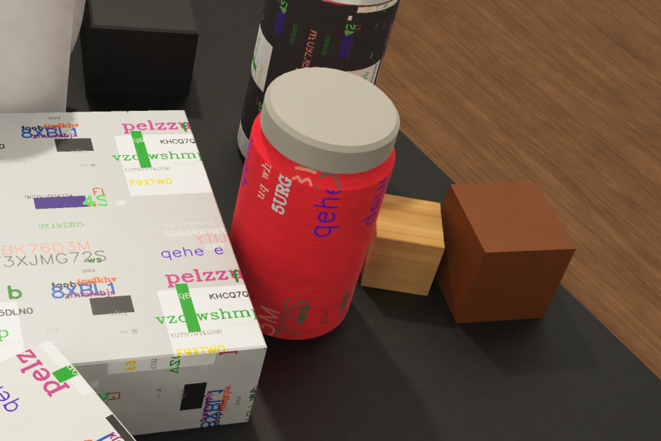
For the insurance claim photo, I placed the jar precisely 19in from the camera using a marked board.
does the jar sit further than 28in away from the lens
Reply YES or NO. NO.
